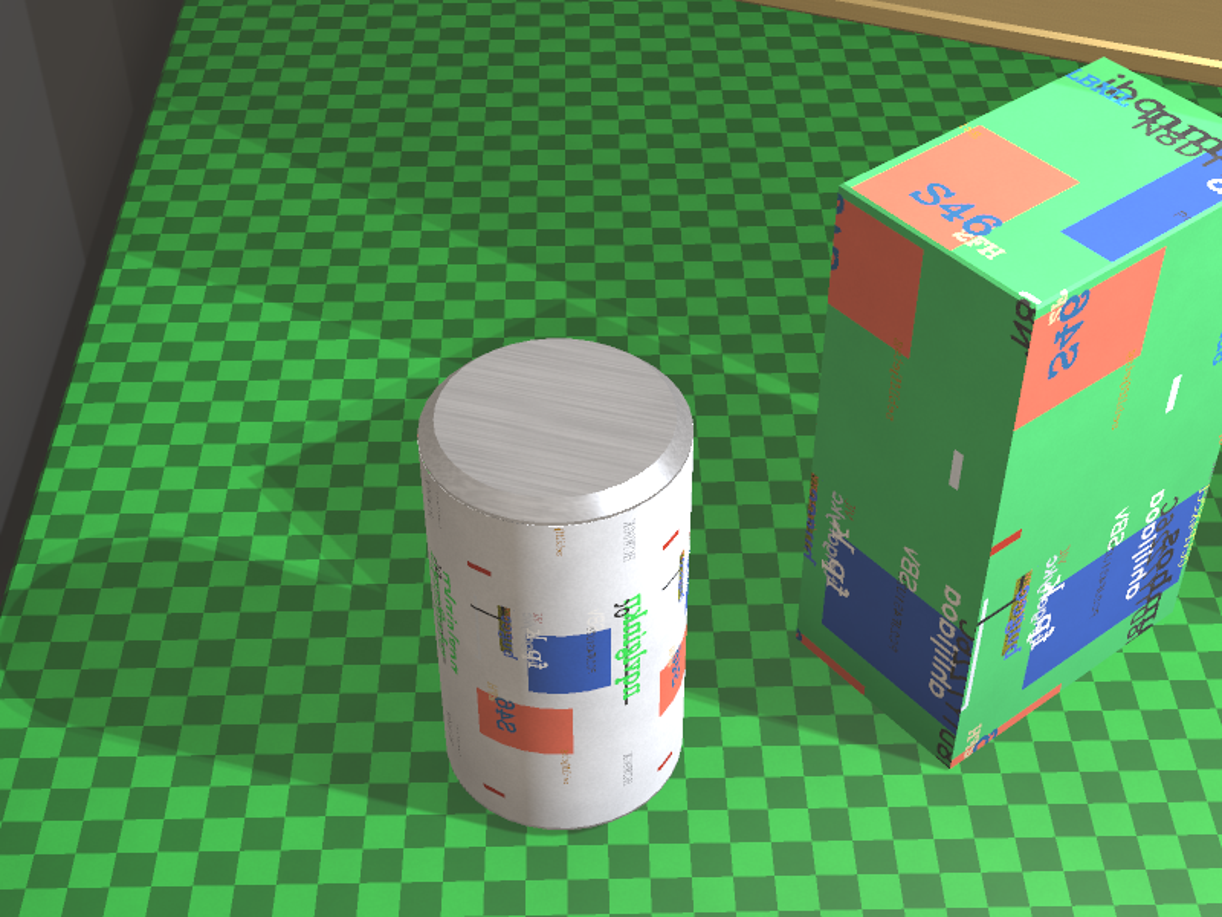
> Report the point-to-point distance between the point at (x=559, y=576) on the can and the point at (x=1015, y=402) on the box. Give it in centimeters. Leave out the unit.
11.2
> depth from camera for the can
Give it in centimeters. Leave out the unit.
43.9
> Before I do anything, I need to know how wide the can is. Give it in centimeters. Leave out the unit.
6.3
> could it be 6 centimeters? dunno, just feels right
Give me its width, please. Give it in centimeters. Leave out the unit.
6.3
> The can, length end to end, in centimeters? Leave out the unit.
13.2
